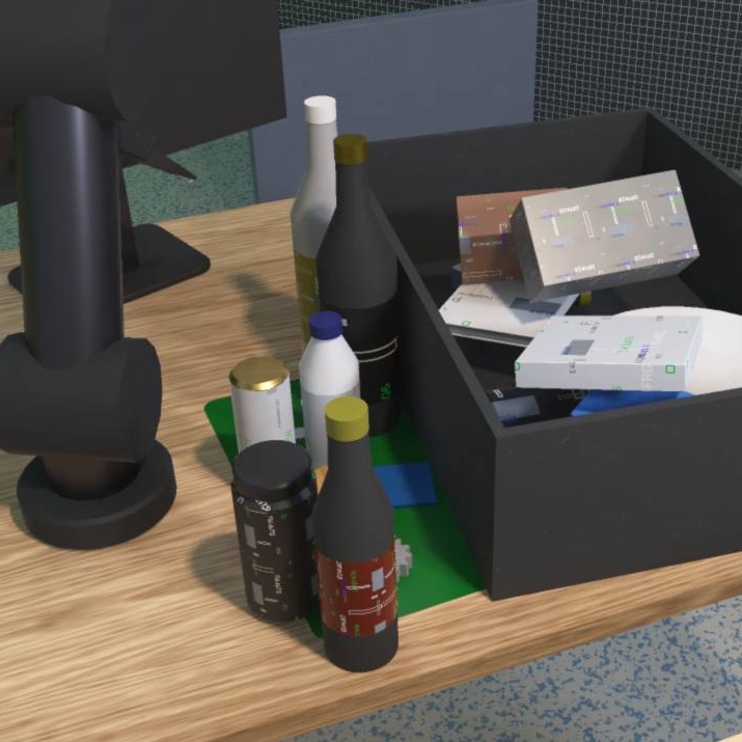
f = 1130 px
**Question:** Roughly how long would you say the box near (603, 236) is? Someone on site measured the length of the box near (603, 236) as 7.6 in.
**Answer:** 7.6 in

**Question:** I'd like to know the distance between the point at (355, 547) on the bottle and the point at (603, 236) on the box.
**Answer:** Roughly 20.7 in

